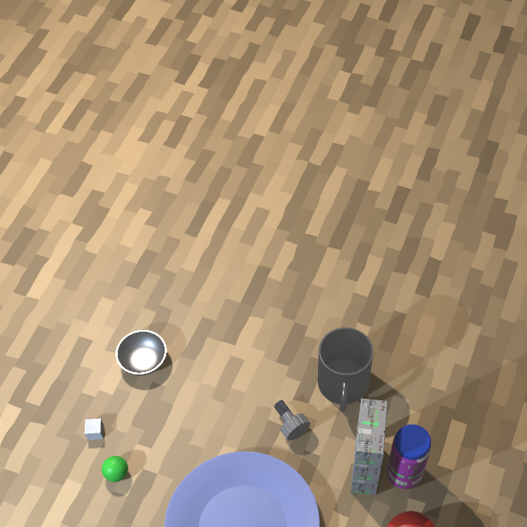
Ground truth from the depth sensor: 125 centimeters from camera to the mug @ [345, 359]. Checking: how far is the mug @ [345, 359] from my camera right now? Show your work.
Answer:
Depth ~ 125.0 cm (given)
There's nothing to calculate: the depth is 125.0 cm.
